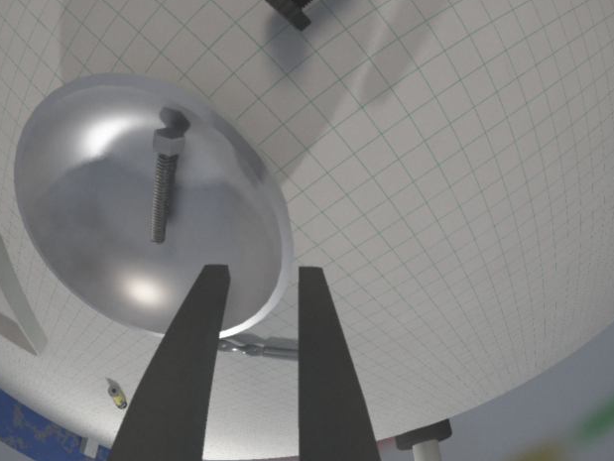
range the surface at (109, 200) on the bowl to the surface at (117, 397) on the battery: 0.252 m
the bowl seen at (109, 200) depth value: 0.095 m
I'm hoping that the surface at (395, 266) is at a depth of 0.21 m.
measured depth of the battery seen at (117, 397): 0.219 m
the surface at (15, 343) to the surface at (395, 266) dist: 0.344 m
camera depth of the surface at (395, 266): 0.124 m
